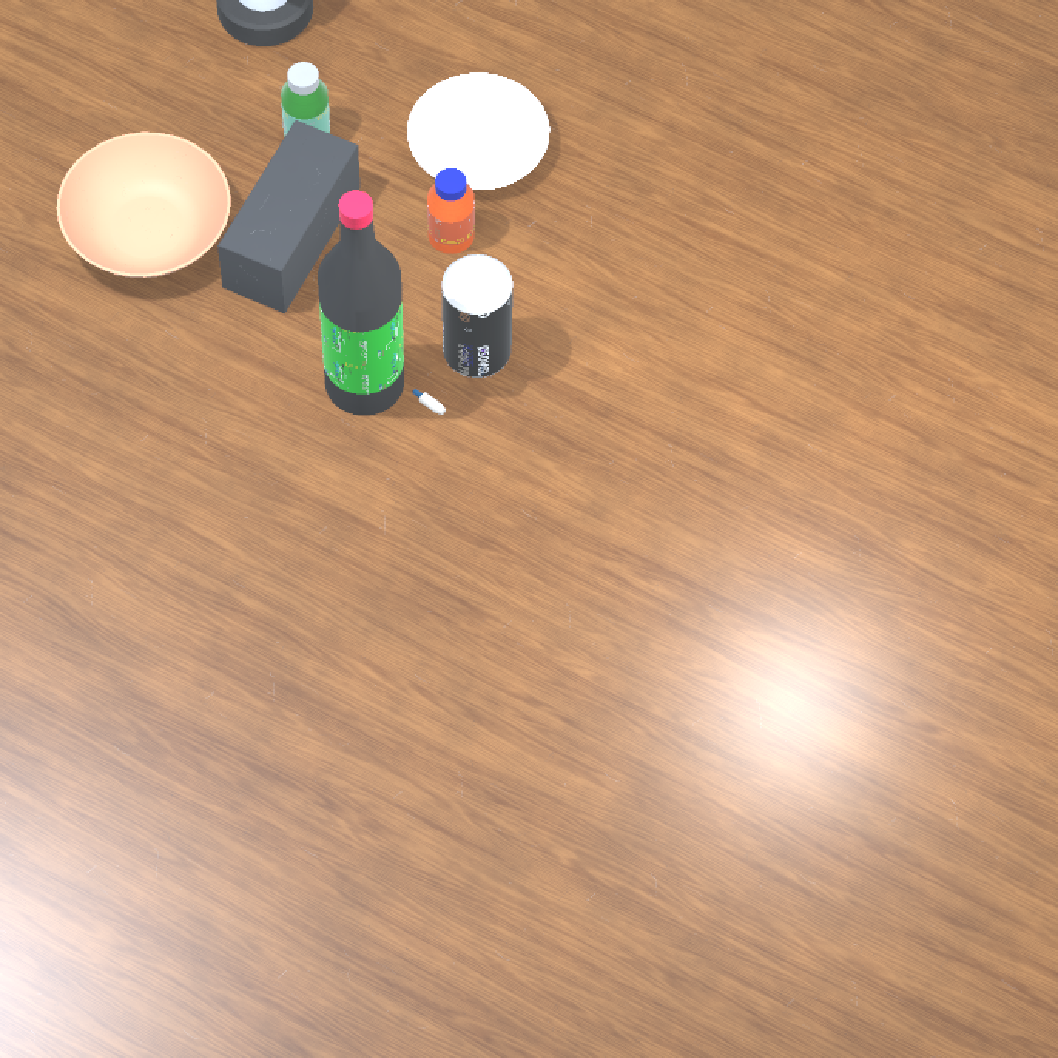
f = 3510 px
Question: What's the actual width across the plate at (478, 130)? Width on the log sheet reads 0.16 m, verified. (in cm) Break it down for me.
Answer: Physical size ≈ 16.0 cm, as given
Answer: 16.0 cm
